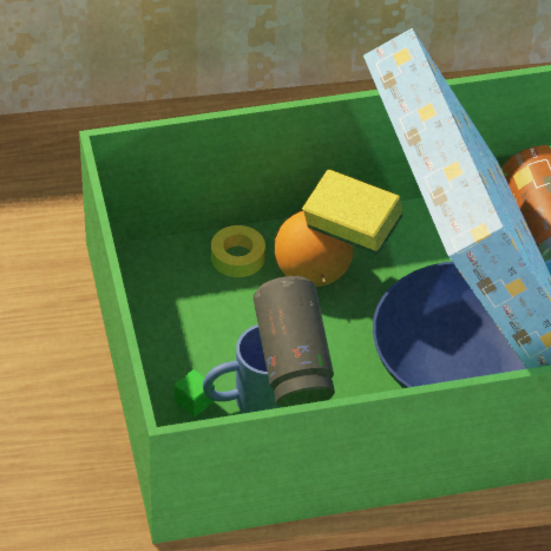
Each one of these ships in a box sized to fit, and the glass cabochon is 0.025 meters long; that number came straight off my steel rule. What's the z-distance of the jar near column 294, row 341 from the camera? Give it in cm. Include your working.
Real size ≈ 12.3 cm
Endpoints: (281, 277), (306, 402)
Size in the image = √((306 − 281)² + (402 − 277)²) = 127 px
Focal length ≈ 2340 px
Distance = focal length × real size / size in the image = 2340 × 12.3 / 127 = 226.6 cm
